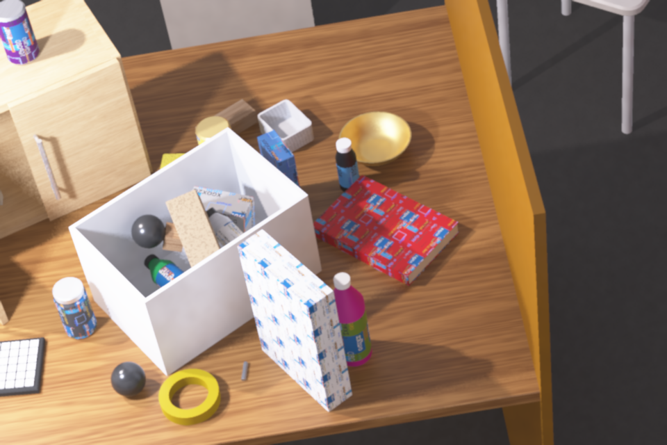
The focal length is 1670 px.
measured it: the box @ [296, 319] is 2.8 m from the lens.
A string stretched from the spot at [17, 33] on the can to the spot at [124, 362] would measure 0.7 m.
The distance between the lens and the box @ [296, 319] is 2.8 m.
